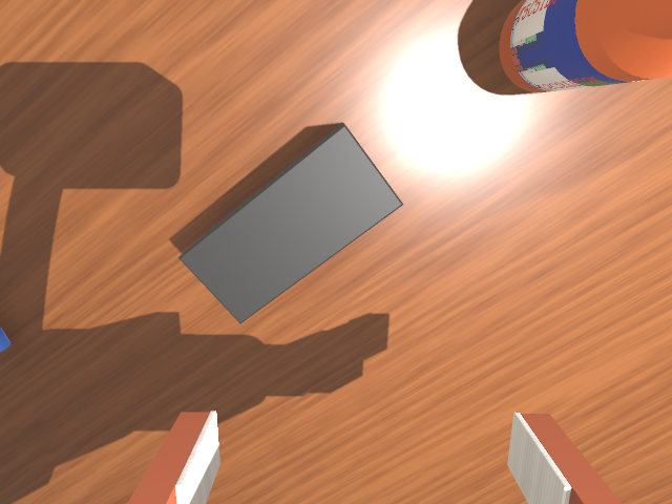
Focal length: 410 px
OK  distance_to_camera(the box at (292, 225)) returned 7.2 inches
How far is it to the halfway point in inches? 3.6 inches.
